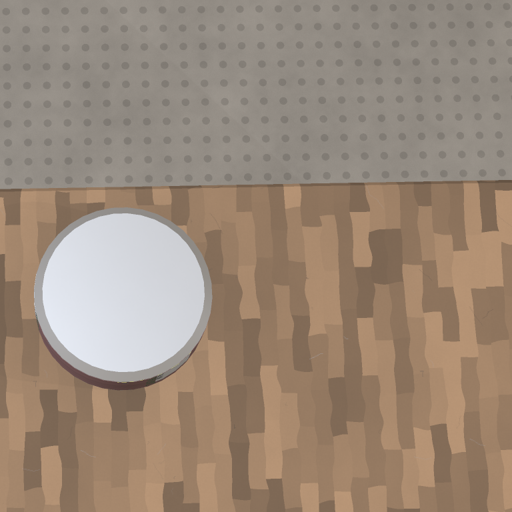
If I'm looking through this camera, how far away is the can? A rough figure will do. About 76 cm.
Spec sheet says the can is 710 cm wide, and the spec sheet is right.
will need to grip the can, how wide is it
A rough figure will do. Roughly 8 cm. The 710 cm figure must have the wrong number or unit.
